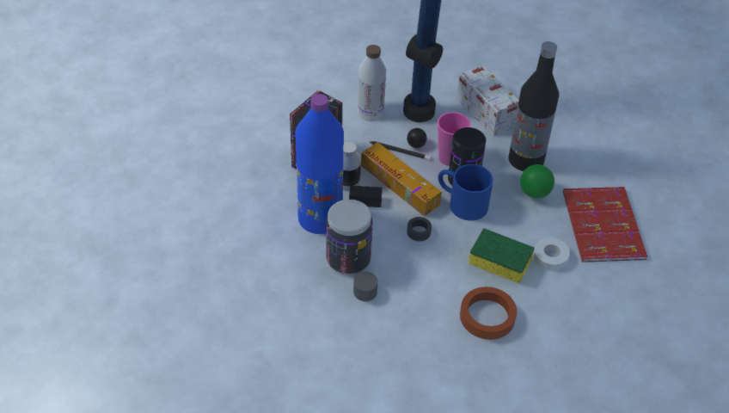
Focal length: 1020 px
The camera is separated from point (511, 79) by 2.3 m.
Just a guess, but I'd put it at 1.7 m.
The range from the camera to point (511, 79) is 2.3 m.
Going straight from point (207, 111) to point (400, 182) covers 0.5 m.
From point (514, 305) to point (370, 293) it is 0.3 m.
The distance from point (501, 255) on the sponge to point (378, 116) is 0.5 m.
